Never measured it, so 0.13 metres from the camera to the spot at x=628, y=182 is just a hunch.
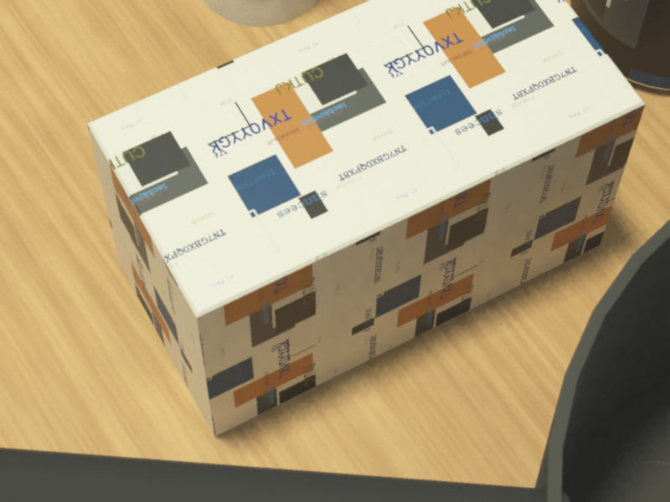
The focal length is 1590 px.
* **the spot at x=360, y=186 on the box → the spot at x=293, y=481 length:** 0.107 metres.
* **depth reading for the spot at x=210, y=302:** 0.398 metres.
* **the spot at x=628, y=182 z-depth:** 0.51 metres.
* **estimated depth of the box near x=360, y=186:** 0.414 metres.
